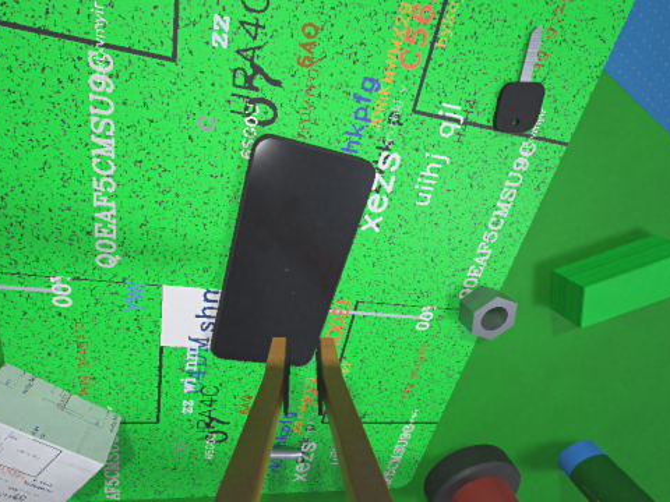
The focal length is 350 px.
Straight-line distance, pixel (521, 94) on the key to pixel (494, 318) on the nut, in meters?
0.151 m

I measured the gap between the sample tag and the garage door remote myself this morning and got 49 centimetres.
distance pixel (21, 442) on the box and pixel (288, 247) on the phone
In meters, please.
0.188 m

